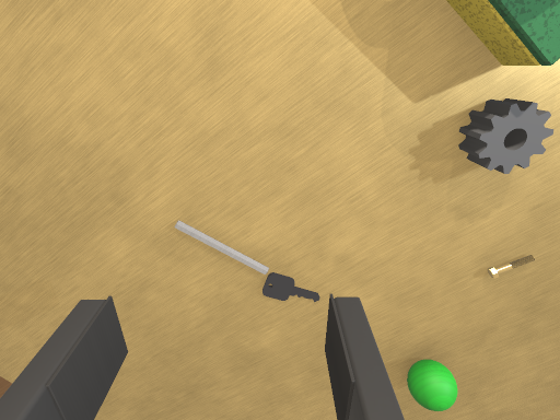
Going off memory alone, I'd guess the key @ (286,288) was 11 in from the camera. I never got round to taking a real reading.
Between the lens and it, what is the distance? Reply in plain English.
10 in, roughly.
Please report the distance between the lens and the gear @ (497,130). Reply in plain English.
Roughly 7 in from the viewpoint.
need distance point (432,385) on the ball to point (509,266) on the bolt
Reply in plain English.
About 5 in apart.
